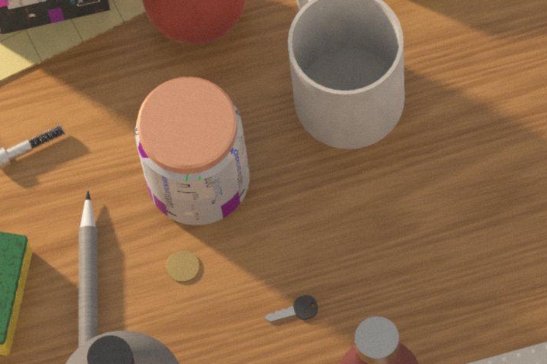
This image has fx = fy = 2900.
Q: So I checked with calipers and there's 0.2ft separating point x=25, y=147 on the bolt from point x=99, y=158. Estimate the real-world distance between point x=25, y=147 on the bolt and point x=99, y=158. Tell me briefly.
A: Straight line: 0.2ft.
